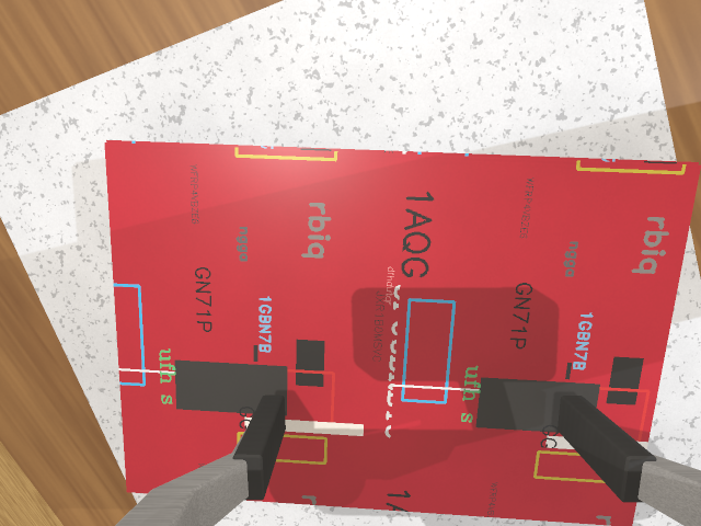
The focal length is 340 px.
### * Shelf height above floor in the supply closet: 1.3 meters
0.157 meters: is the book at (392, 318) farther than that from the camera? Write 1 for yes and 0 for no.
0

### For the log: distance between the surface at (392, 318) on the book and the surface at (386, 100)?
0.082 meters.

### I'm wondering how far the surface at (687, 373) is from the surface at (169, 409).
0.208 meters.

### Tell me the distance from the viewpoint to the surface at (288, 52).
0.129 meters.

